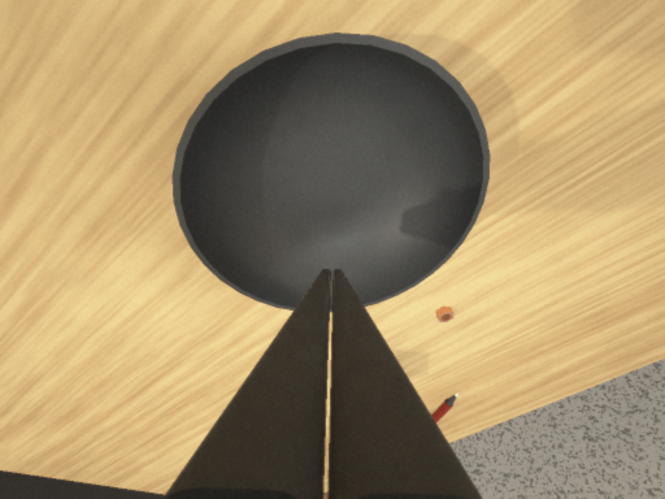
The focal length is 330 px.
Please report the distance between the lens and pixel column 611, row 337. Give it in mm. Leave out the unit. 350
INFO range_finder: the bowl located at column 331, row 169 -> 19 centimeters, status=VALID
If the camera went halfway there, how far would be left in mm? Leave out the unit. 95
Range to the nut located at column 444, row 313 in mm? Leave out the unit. 285
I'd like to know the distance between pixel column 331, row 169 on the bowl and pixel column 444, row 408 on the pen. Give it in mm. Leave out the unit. 348
